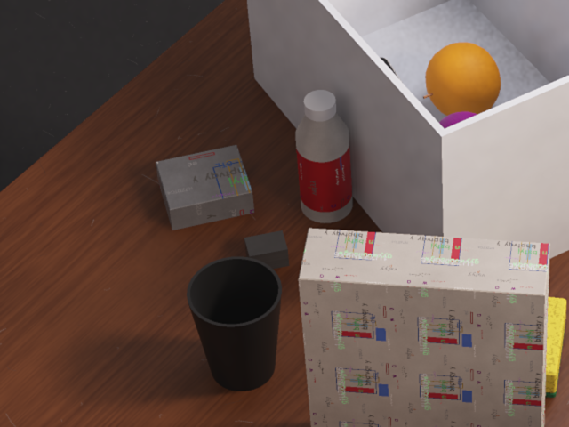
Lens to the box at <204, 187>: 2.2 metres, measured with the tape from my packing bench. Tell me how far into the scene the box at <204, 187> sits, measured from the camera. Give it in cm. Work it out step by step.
Distance ≈ 220.0 cm (given)
So the depth is 220.0 cm.
